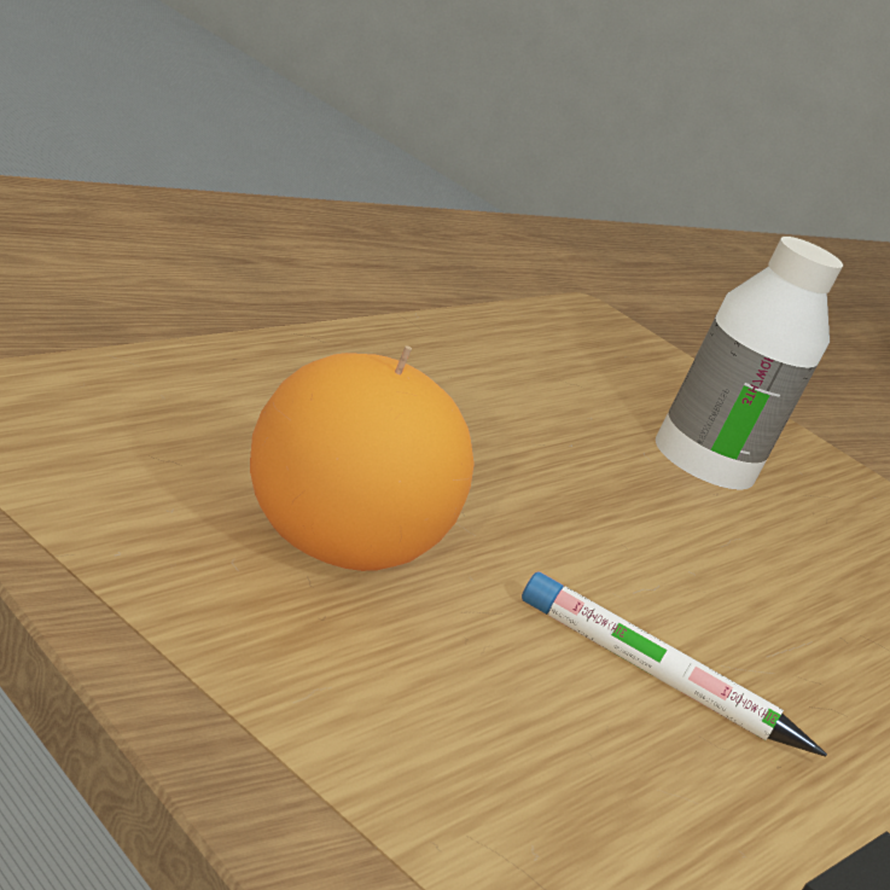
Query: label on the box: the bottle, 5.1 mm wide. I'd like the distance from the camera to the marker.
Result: 63.9 cm
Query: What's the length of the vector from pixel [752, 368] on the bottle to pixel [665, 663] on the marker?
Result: 21.2 cm
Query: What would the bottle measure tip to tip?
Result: 11.8 cm
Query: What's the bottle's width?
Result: It looks closer to 5.1 cm, so I'd double-check that 5.1 mm.
